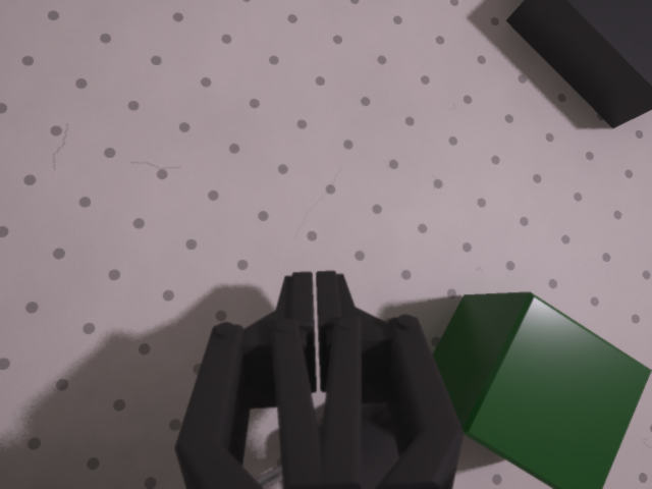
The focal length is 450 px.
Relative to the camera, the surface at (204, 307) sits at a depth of 16.3cm.
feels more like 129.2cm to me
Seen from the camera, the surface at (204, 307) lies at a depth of 16.3cm.
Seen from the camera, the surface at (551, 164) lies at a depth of 19.3cm.
